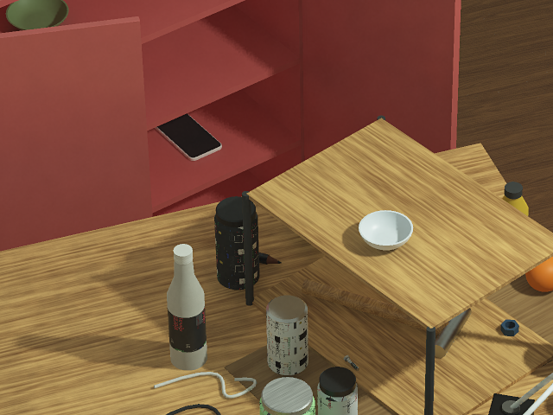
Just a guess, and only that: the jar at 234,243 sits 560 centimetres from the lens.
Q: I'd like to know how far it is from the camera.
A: Seen from the camera, the jar at 234,243 lies at a depth of 422 centimetres.
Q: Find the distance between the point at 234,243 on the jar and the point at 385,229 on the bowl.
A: Going straight from the point at 234,243 on the jar to the point at 385,229 on the bowl covers 31 centimetres.
